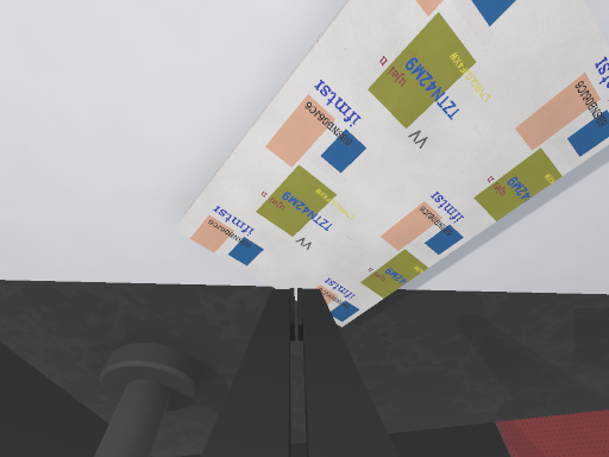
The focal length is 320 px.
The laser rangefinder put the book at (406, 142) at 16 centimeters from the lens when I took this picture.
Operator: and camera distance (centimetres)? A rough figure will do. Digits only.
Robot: 16
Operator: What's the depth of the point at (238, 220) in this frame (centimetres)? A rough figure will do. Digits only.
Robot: 19
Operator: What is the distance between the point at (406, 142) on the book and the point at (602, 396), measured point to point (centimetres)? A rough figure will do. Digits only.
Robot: 39
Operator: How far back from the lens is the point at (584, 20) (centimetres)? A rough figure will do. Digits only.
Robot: 13
